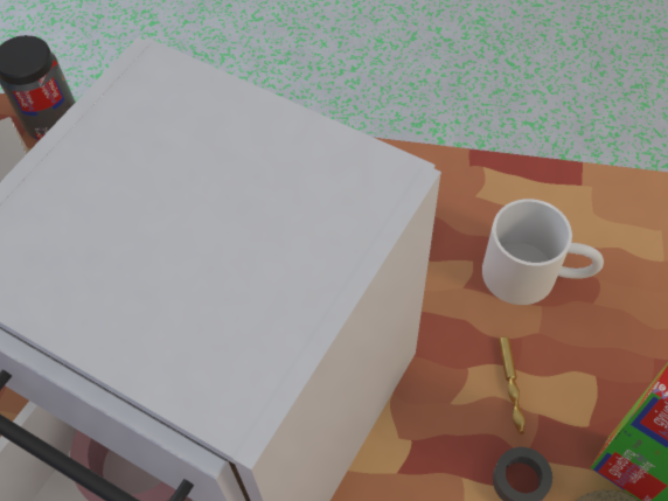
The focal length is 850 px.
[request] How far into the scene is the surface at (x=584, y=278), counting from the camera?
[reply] about 0.844 m
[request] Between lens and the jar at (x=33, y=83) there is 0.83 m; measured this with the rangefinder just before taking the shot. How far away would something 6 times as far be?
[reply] 4.98 m
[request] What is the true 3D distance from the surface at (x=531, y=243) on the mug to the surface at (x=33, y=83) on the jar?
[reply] about 0.509 m
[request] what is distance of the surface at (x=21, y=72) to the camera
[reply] about 0.817 m
